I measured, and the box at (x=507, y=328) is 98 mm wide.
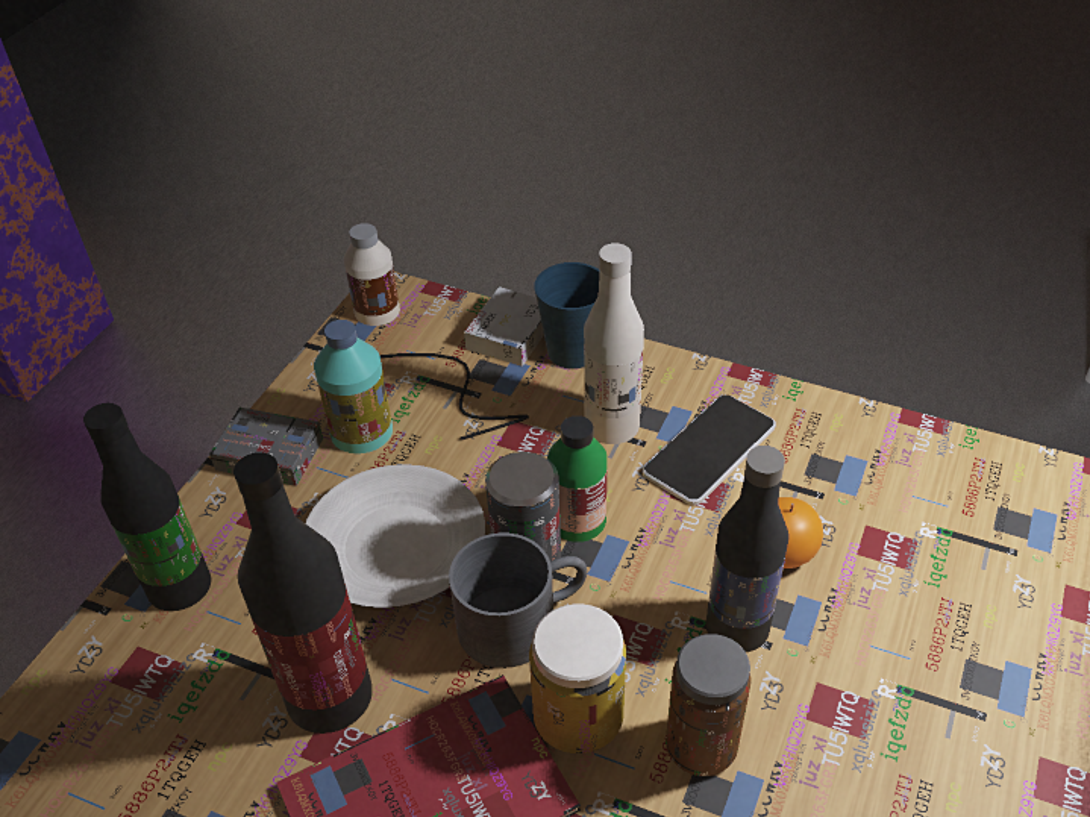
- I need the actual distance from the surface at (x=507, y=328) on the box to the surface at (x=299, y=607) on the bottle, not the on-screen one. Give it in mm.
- I get 647 mm.
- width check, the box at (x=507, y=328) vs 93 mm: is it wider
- yes
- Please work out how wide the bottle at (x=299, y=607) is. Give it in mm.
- 87 mm wide.
